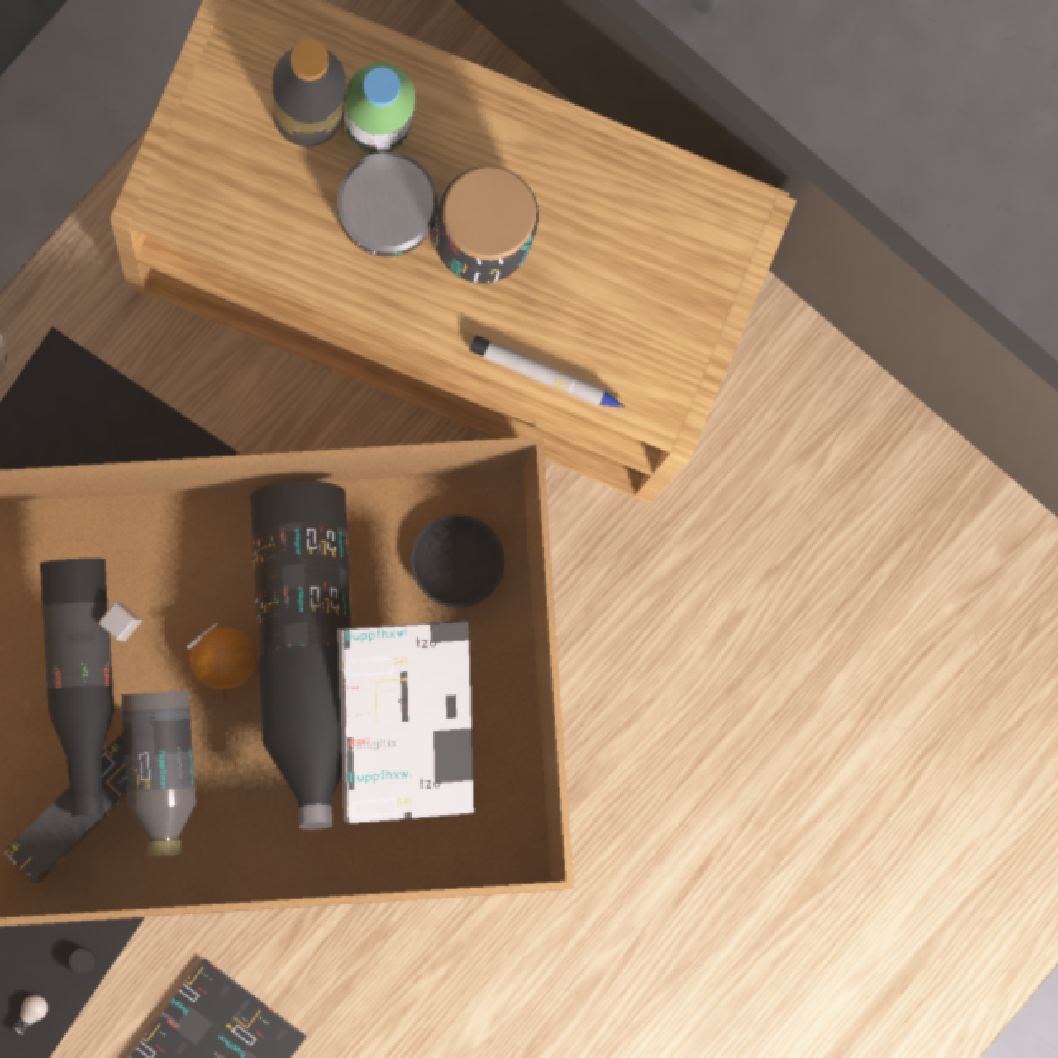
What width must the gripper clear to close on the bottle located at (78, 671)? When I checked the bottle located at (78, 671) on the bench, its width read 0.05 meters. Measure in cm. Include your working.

True size = 5.0 cm (given)
Answer: 5.0 cm
